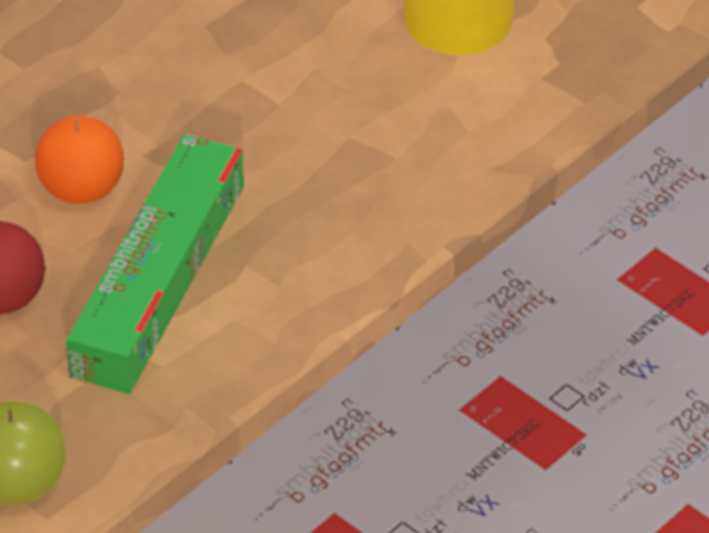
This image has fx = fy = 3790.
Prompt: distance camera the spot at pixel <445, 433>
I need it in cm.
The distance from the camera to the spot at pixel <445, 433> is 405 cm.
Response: 405

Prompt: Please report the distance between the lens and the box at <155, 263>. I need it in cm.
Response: 288

